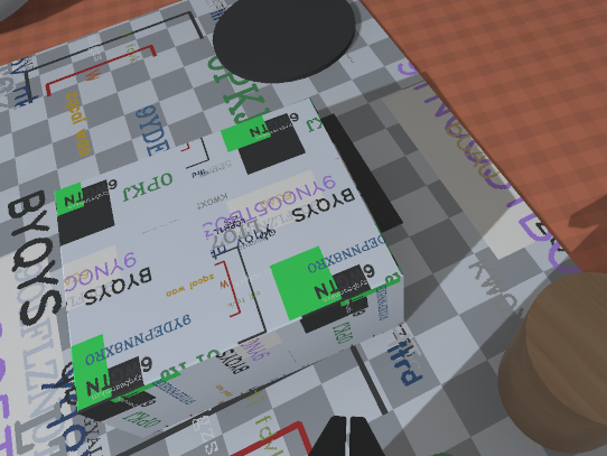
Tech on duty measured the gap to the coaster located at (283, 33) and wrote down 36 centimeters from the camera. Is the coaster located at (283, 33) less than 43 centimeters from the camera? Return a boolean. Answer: True
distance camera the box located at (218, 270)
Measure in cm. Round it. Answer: 21 centimeters
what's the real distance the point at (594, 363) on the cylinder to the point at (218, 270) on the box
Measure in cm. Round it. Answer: 14 centimeters
